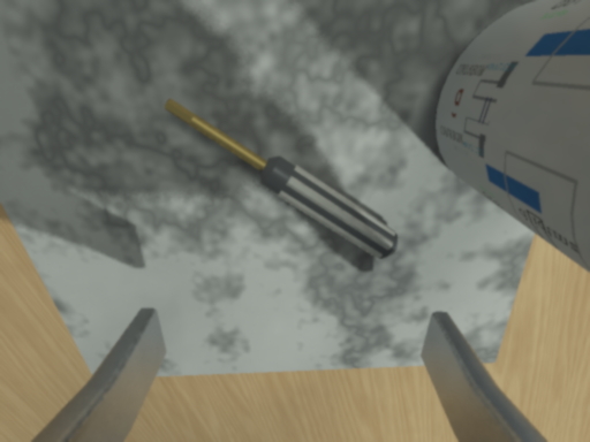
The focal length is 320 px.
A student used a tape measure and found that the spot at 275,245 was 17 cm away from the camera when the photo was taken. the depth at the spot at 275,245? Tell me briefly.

Depth: 17 cm.

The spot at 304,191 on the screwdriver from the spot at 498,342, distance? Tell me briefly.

17 cm

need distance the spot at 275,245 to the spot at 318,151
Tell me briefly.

6 cm

